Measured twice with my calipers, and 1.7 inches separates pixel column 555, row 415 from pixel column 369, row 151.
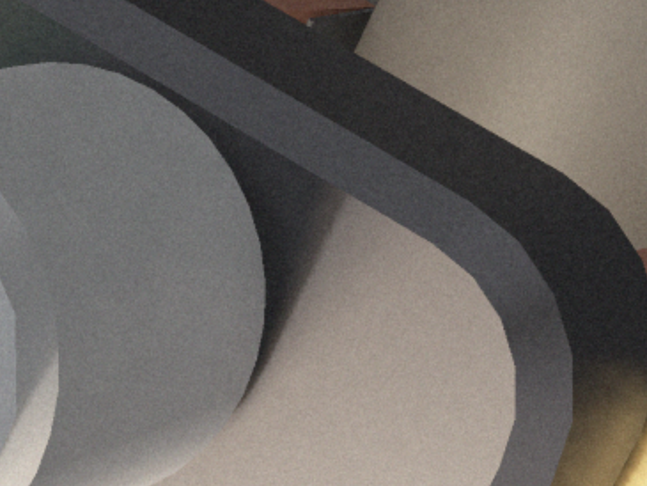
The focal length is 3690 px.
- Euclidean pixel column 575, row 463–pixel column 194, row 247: 2.5 inches
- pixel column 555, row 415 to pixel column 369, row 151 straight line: 1.7 inches
